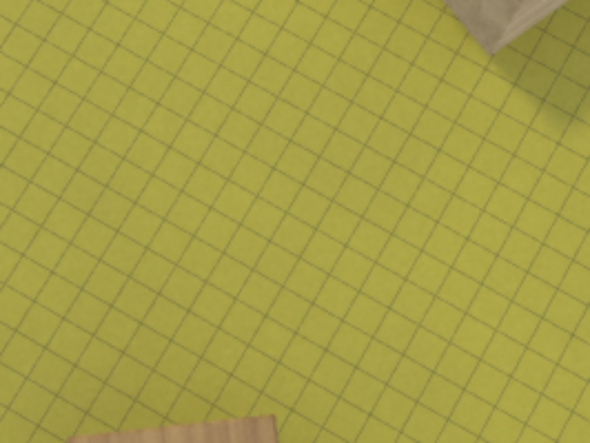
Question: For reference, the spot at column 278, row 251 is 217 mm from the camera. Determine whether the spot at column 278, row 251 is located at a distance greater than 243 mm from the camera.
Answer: No.

